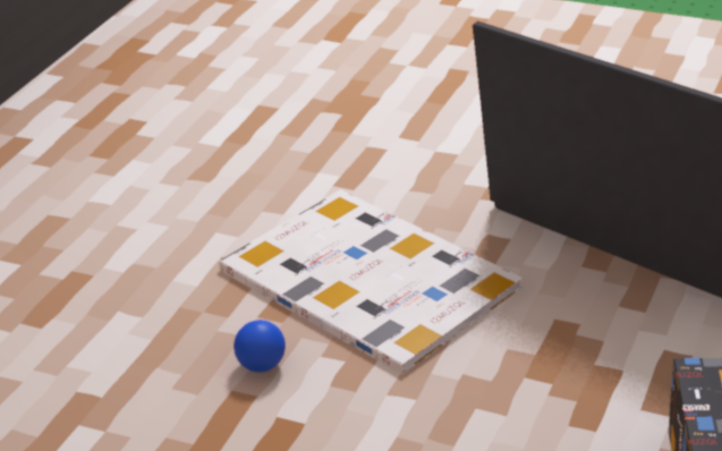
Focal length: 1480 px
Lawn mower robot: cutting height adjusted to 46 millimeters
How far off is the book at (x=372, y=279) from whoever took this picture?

1315 millimeters

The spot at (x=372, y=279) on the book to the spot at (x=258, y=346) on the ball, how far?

150 millimeters

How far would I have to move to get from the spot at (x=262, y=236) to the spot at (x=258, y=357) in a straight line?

198 millimeters

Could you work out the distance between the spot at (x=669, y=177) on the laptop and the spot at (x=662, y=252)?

87 millimeters

